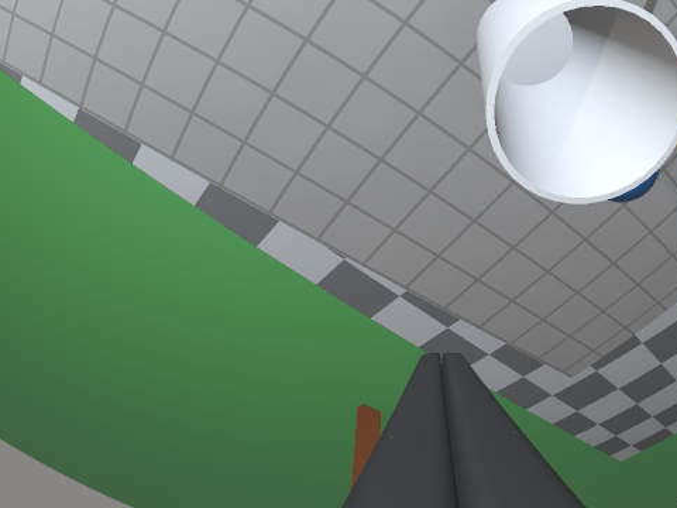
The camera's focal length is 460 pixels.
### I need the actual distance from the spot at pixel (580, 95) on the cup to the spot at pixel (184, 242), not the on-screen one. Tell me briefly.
About 52.7 inches.

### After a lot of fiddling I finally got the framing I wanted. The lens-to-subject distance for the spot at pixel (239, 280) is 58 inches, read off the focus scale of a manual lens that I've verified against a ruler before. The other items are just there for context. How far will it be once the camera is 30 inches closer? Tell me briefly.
It works out to 28 inches.

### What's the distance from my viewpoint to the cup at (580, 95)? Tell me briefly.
Depth: 8.1 inches.

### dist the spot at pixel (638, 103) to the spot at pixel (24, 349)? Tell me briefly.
It comes to 102.2 inches.

